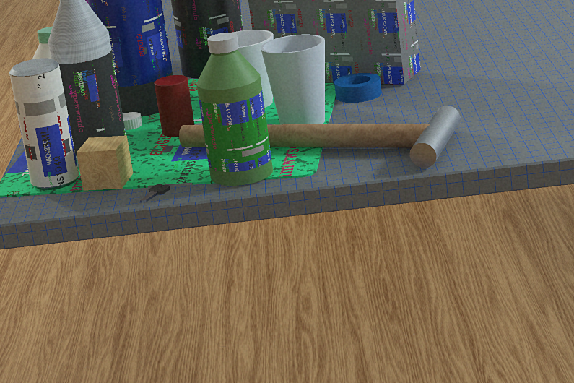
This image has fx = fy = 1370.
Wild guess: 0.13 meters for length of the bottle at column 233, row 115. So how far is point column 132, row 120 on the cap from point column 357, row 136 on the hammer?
0.3 meters

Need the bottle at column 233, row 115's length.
0.15 meters

